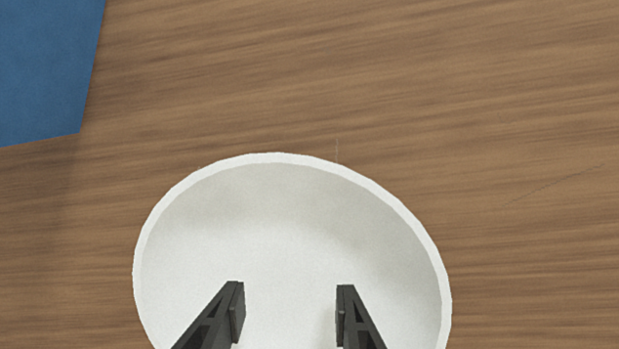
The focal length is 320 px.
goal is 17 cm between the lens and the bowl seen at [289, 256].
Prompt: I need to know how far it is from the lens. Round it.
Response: 13 cm

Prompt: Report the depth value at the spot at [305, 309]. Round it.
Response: 14 cm

